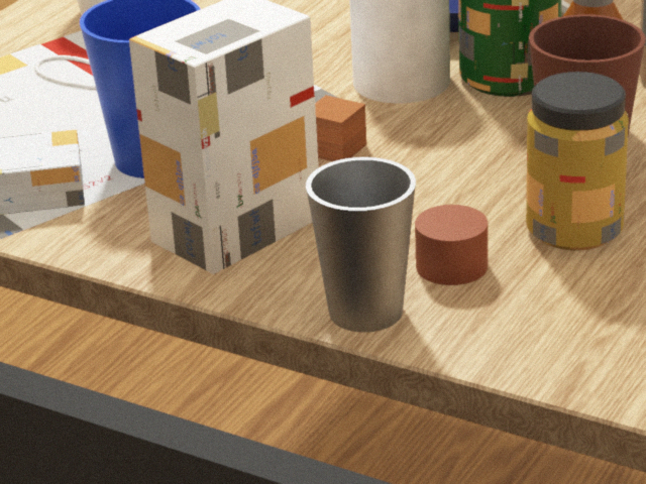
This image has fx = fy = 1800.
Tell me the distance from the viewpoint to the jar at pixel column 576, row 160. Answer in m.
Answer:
1.163 metres
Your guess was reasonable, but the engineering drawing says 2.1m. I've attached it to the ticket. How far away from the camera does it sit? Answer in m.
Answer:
2.1 metres
